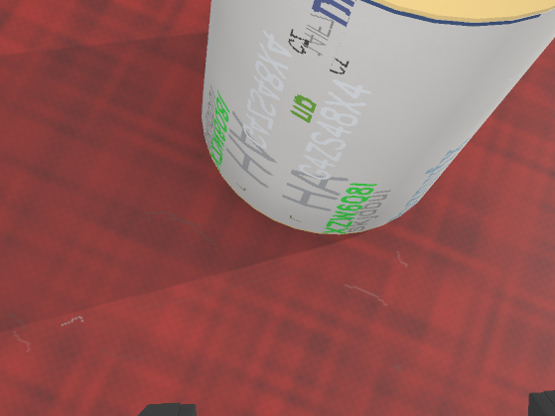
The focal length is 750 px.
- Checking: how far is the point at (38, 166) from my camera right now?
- The z-distance from the camera to the point at (38, 166) is 0.212 m.
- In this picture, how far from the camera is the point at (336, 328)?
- Seen from the camera, the point at (336, 328) lies at a depth of 0.206 m.
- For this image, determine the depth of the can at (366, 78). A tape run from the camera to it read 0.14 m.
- Seen from the camera, the can at (366, 78) lies at a depth of 0.14 m.
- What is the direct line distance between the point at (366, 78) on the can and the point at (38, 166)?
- Measured in 3D, the distance from the point at (366, 78) on the can to the point at (38, 166) is 0.115 m.
